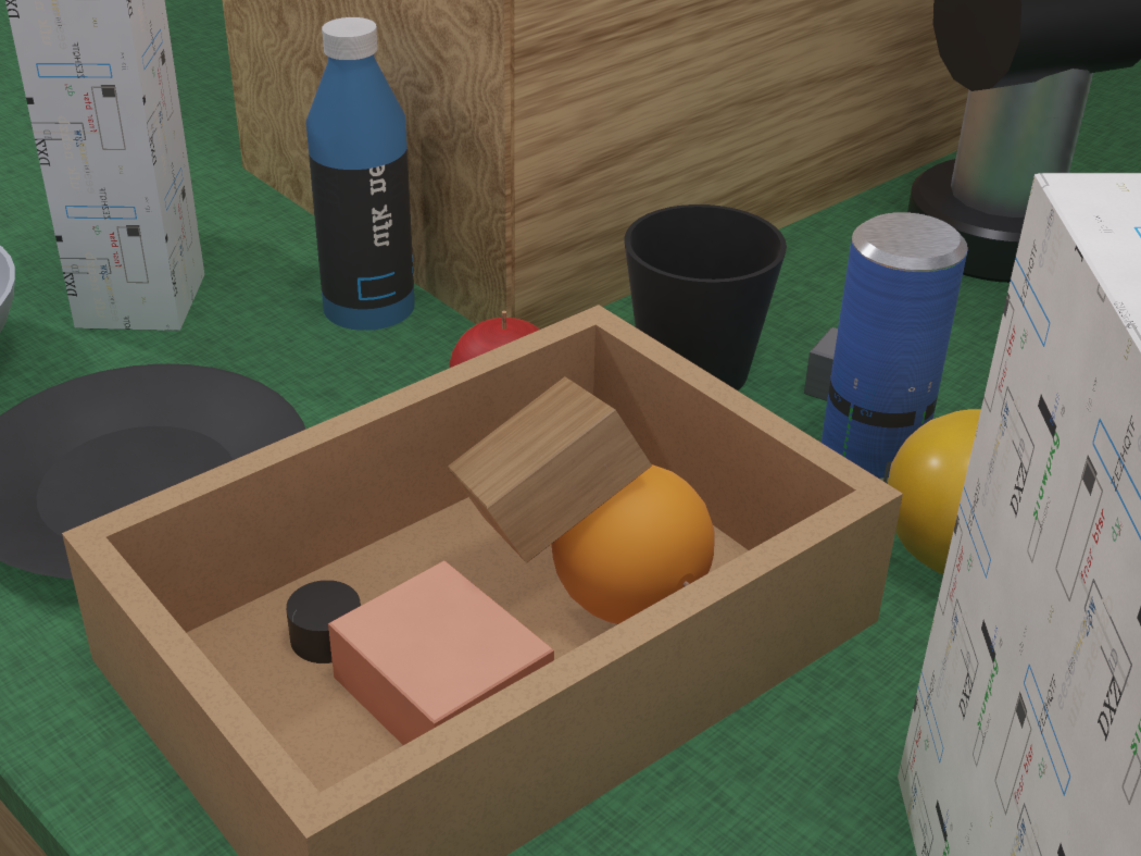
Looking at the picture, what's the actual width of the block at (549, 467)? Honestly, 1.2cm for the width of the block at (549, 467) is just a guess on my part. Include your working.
Distance ~ 61.1 cm
Opposite edges: (483, 517), (617, 414)
Span in the image = sqrt((617 - 483)**2 + (517 - 414)**2) = 169 px
Focal length ~ 1450 px
Real span = distance * span in the image / focal length = 61.1 * 169 / 1450 = 7.1 cm
